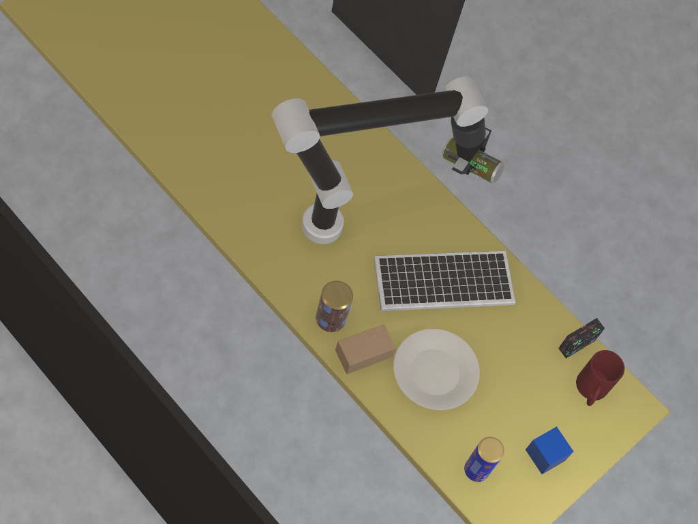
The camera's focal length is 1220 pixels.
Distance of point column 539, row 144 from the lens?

3.7 m

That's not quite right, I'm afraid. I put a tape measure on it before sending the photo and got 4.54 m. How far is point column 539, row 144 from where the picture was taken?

4.54 m

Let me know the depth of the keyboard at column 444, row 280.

3.29 m

